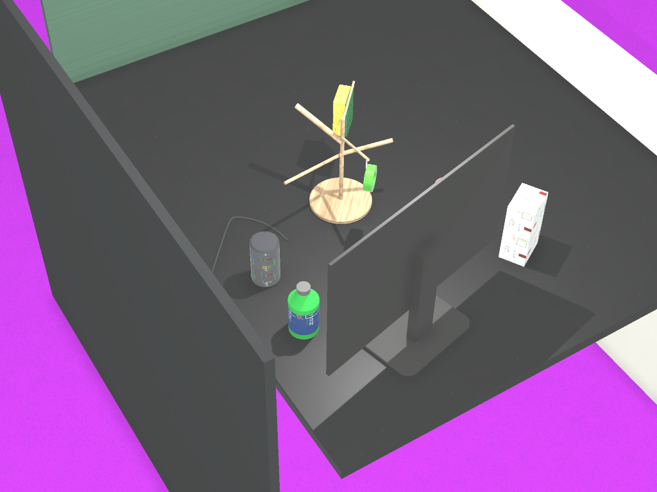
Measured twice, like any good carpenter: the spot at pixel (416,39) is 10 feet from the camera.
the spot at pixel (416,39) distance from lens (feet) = 10
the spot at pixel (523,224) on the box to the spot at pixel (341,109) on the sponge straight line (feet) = 1.5
